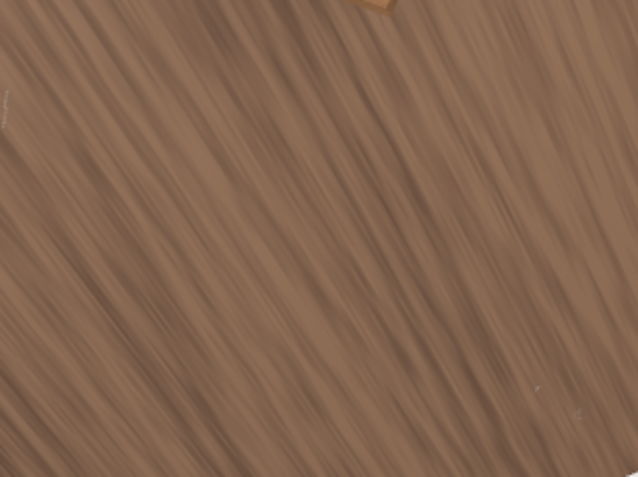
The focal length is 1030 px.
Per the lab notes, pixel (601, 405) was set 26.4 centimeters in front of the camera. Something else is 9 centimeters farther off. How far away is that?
35.4 centimeters
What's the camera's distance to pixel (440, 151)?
23 centimeters
